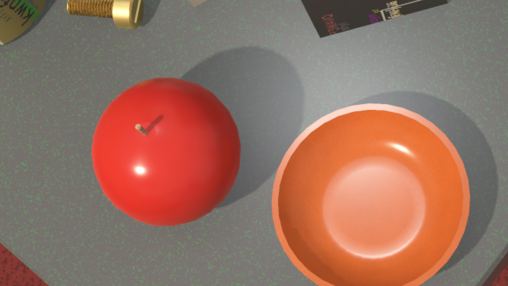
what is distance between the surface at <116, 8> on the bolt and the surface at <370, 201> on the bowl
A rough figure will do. roughly 16 centimetres
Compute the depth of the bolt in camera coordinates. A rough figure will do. roughly 60 centimetres
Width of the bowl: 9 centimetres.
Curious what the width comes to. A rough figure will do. 9 centimetres
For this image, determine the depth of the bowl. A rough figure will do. roughly 55 centimetres
